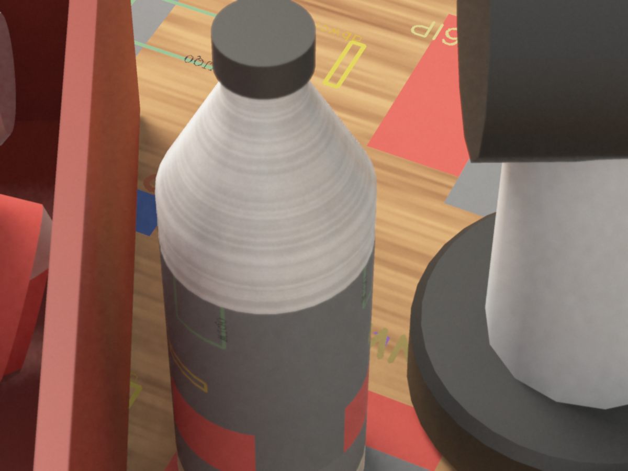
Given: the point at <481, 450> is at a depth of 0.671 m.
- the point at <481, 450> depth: 0.671 m
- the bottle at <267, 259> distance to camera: 0.564 m
